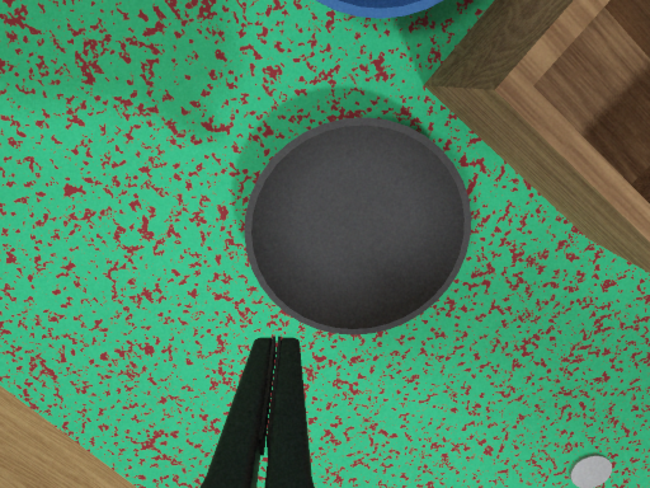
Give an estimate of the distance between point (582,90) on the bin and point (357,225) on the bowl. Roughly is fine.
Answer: 4 in
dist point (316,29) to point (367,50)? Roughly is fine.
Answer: 1 in
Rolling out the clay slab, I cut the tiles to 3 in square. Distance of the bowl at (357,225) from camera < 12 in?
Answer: yes
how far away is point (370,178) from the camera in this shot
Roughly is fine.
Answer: 8 in
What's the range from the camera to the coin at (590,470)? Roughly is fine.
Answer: 11 in
